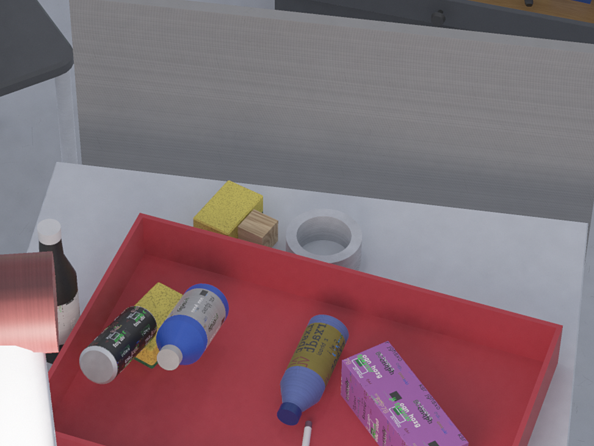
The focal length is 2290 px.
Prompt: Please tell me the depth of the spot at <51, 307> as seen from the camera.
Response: Depth: 2.15 meters.

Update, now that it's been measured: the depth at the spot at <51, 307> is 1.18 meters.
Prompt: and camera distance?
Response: It's 1.18 meters away.

